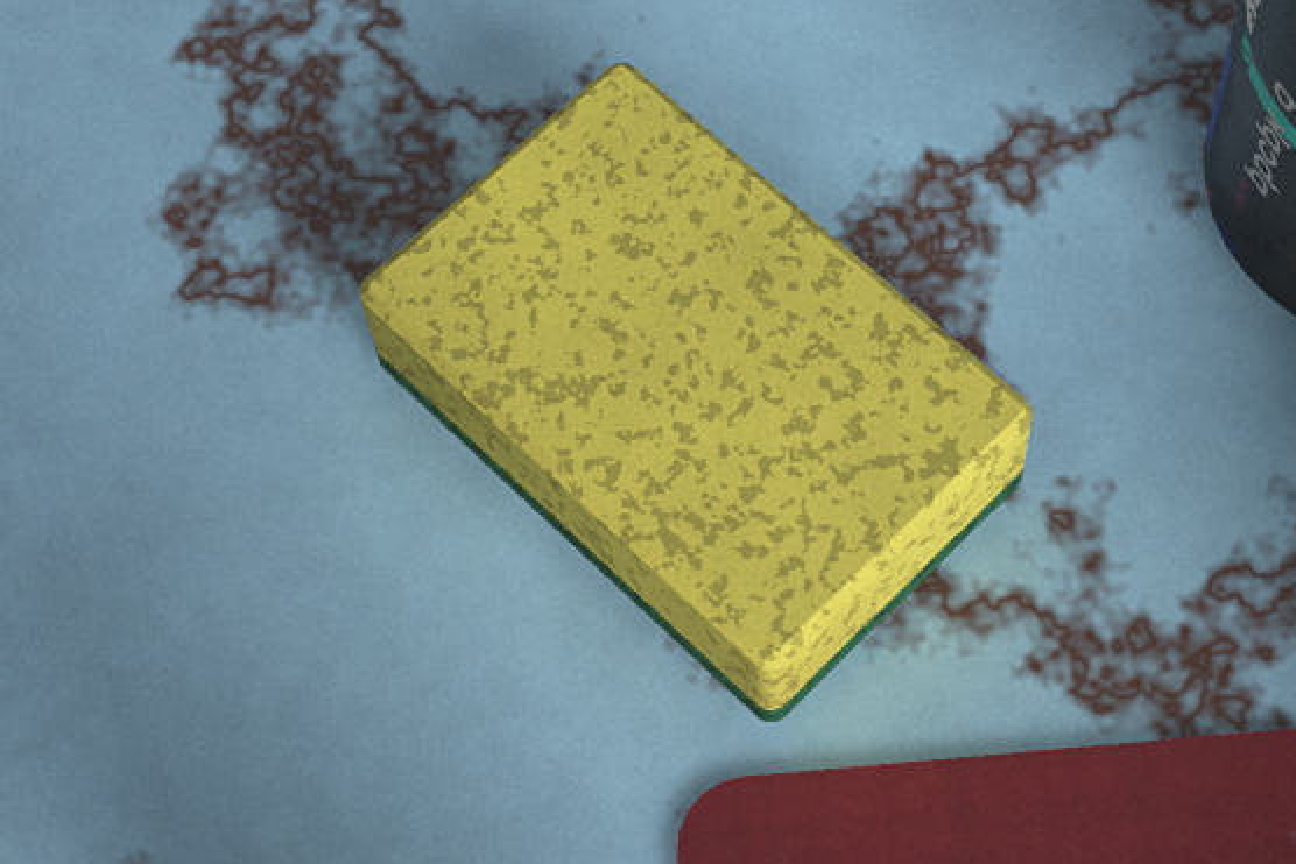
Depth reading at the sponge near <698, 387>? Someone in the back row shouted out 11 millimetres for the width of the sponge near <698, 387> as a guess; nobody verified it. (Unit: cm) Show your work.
Actual size ≈ 7.1 cm
Edge pixels: (556, 527), (828, 235)
Size in the image = sqrt((828 - 556)^2 + (527 - 235)^2) = 399 px
Focal length ≈ 2990 px
Distance from the camera = focal length * actual size / size in the image = 2990 * 7.1 / 399 = 53.2 cm
